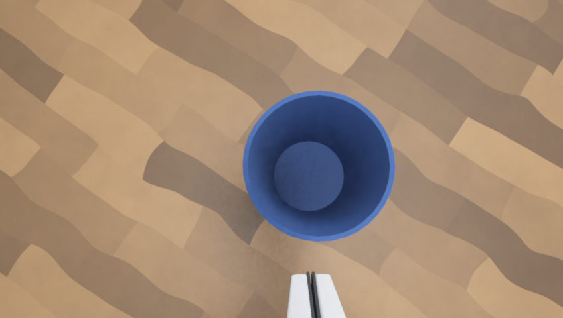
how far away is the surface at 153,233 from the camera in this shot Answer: Maybe 308 mm.
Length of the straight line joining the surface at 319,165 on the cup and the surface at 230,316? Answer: That's roughly 138 mm.
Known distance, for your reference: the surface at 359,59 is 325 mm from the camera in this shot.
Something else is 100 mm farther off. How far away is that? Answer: That comes to 425 mm.
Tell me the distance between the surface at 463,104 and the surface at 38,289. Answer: 376 mm
